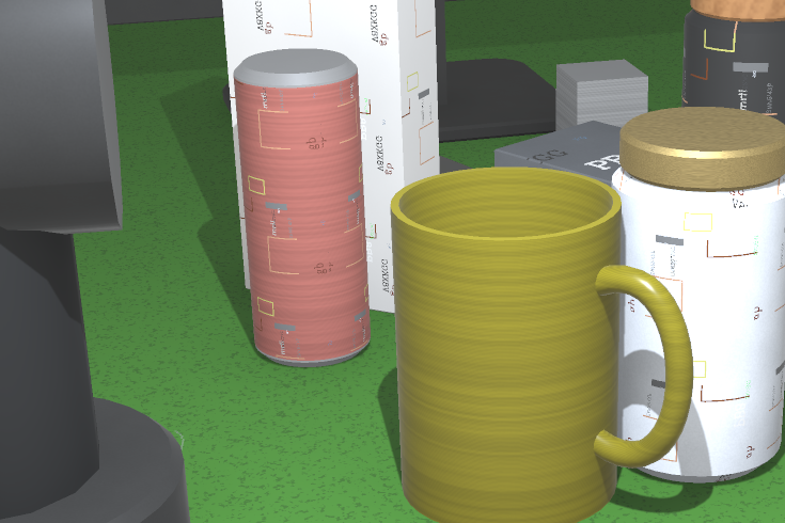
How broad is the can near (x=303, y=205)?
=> I'd put it at 2 in.
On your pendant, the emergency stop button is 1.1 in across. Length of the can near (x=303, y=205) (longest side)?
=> About 5.5 in.
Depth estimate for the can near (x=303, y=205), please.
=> Roughly 28.6 in from the viewpoint.
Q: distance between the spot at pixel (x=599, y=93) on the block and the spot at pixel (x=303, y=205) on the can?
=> roughly 14.2 in
